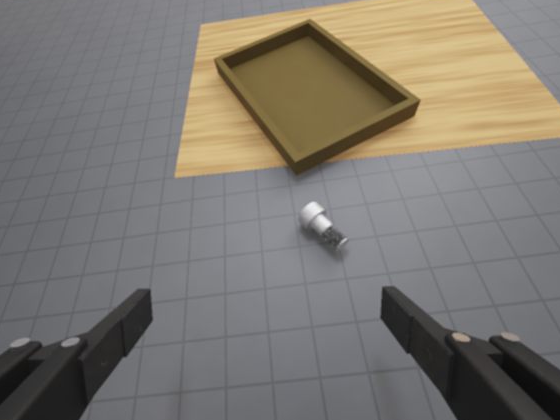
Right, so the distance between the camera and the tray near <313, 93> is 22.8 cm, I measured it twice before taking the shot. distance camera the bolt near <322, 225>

~15.7 cm

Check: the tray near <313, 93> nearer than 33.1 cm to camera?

Yes

